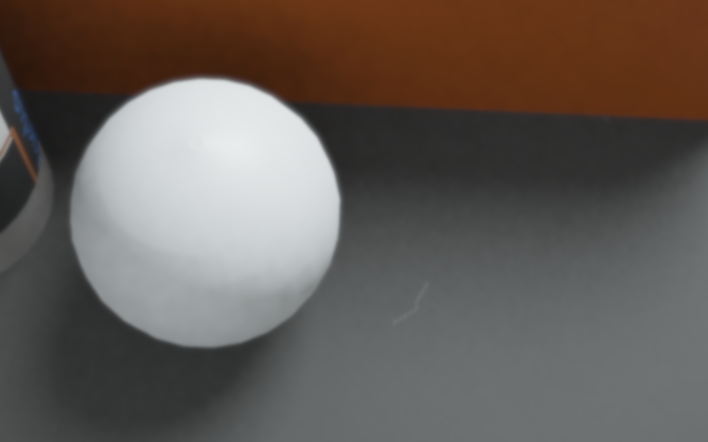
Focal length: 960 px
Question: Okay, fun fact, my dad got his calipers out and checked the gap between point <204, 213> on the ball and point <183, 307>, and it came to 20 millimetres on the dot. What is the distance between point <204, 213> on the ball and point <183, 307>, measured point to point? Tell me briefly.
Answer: Straight line: 20 millimetres.

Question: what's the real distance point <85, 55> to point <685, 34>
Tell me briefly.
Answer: 147 millimetres

